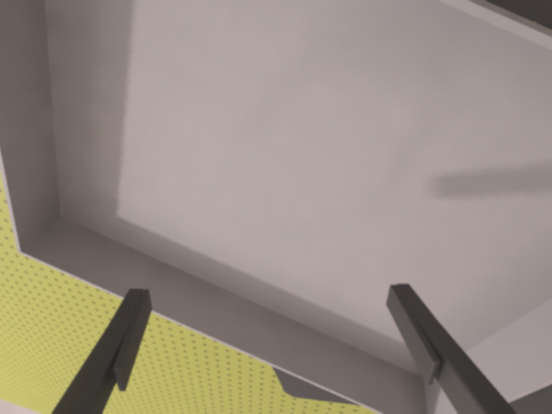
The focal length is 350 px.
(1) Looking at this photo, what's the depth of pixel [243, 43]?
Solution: Approximately 138 mm.
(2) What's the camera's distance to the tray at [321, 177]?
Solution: Approximately 167 mm.
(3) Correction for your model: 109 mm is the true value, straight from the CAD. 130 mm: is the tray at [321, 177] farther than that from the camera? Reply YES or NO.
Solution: NO.
